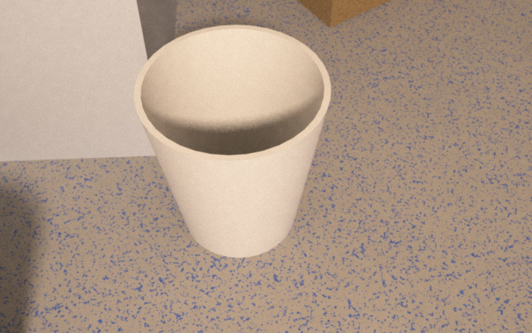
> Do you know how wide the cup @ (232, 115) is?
8.1 centimeters
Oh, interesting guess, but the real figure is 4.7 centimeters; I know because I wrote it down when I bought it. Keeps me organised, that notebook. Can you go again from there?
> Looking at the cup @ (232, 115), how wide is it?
4.7 centimeters
